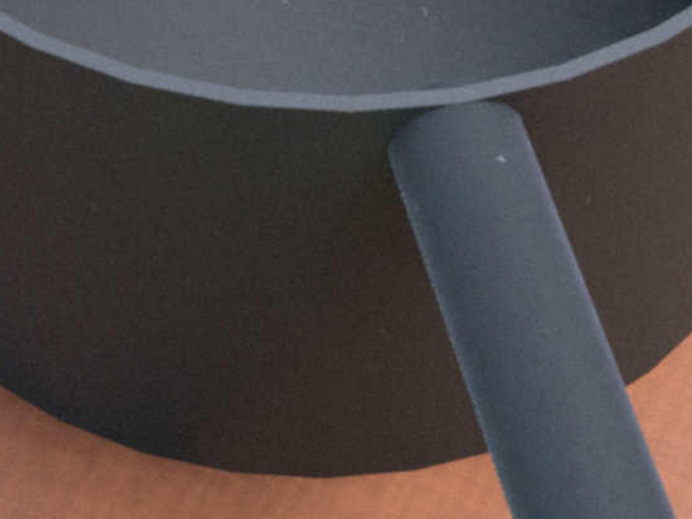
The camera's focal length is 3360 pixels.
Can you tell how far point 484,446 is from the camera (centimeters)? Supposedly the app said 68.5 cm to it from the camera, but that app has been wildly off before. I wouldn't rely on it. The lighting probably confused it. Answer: 62.1 cm
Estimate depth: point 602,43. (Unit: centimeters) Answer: 67.4 cm
